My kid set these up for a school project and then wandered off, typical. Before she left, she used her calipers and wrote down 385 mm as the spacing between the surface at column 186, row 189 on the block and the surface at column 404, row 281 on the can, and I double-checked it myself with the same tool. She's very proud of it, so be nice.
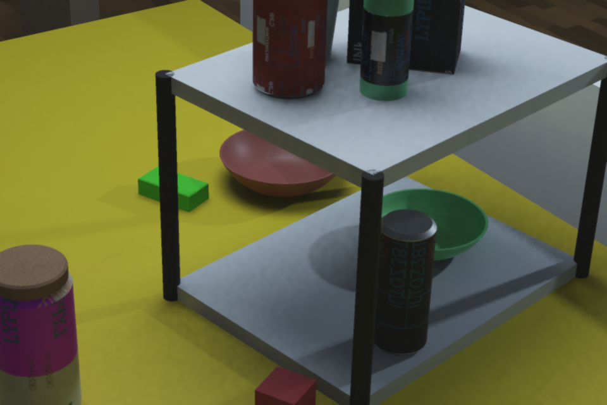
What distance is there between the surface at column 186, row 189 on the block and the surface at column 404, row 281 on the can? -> From what you told me, 385 mm.
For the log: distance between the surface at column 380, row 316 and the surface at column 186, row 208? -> It comes to 351 mm.
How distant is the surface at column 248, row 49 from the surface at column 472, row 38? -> I get 226 mm.
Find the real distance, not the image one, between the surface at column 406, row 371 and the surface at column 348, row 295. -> It comes to 132 mm.
